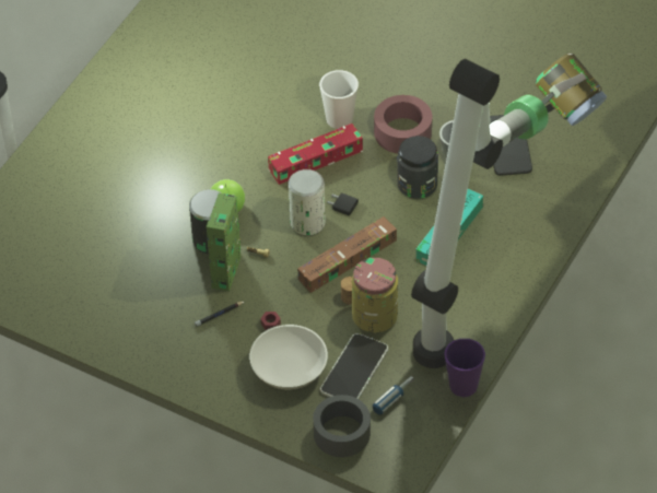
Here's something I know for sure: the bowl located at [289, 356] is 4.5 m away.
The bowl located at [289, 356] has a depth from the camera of 4.5 m.
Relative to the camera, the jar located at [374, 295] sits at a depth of 4.45 m.
